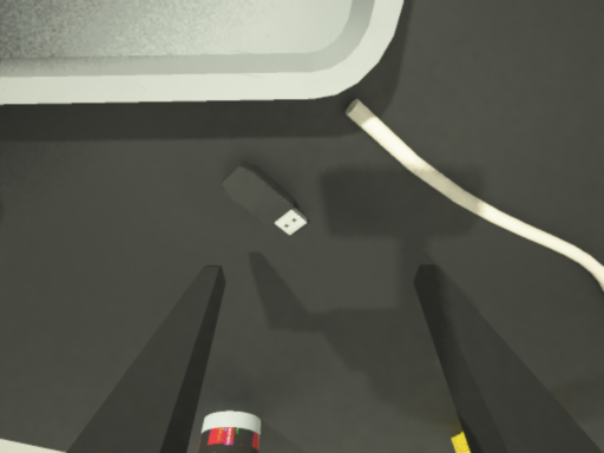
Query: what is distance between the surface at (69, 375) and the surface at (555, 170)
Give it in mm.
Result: 388 mm
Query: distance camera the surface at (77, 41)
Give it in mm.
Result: 94 mm
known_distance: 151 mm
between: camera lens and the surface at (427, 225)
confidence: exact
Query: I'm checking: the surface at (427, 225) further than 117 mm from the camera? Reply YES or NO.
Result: YES
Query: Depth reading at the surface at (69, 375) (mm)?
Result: 256 mm
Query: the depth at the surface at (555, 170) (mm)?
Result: 131 mm
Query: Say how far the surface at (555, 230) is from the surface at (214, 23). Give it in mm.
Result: 192 mm
